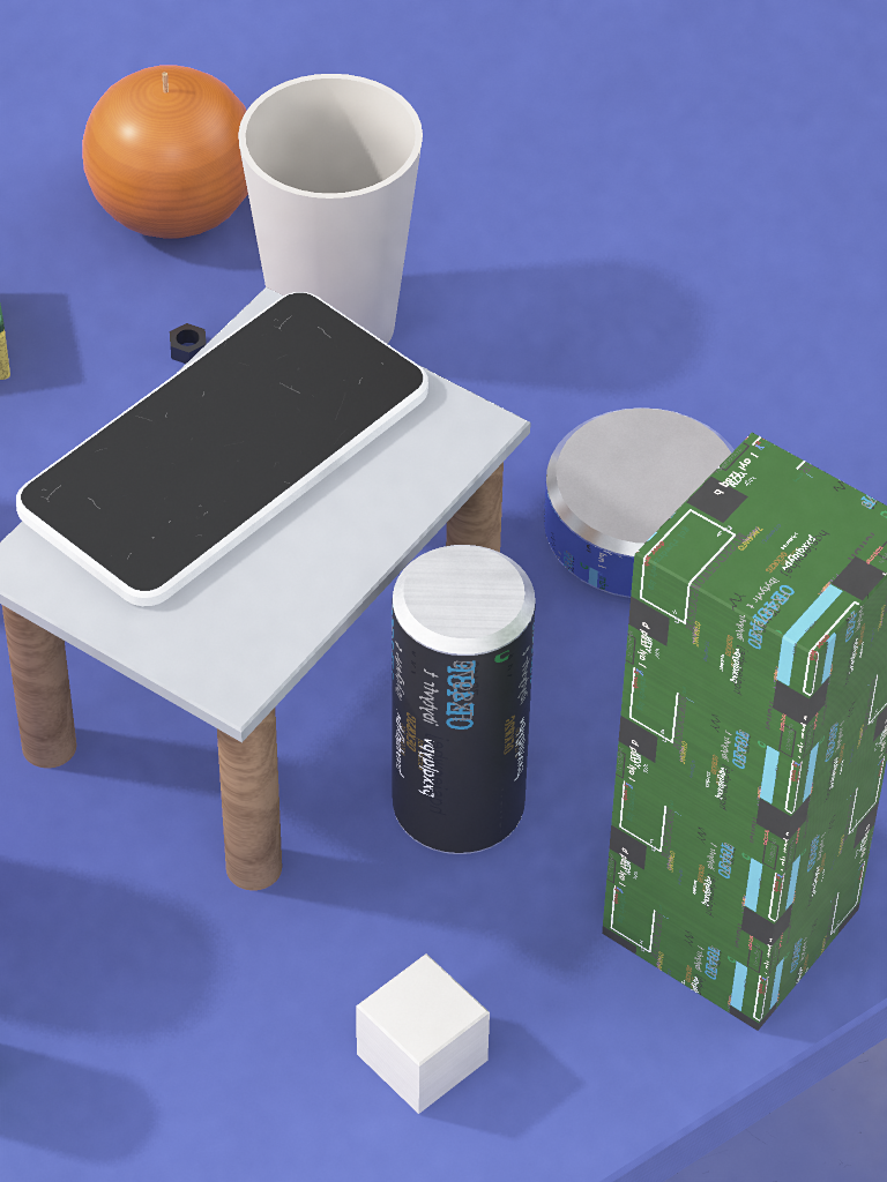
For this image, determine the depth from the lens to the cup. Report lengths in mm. Approx. 1476 mm.
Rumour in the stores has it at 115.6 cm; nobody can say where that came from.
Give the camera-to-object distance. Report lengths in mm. Approx. 1476 mm.
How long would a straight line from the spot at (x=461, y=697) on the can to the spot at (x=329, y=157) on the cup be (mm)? Approx. 335 mm.
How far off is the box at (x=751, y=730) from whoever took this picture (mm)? Approx. 1147 mm.
